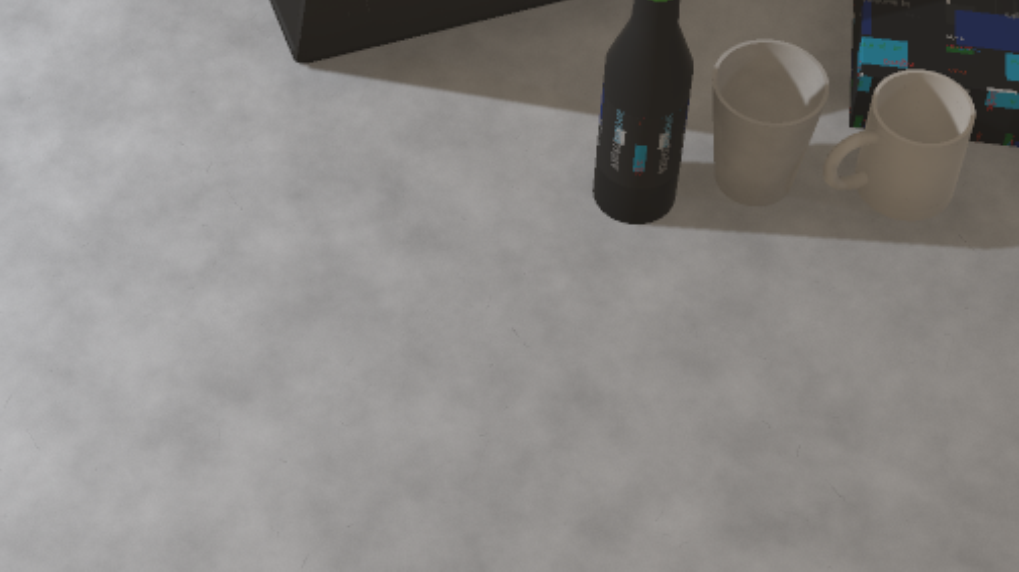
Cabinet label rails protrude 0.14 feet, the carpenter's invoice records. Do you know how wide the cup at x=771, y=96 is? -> The cup at x=771, y=96: about 0.2 feet.
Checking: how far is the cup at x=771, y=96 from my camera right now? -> About 5.2 feet.
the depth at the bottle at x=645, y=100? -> Estimated at 4.8 feet.
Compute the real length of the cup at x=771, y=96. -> 0.4 feet, roughly.
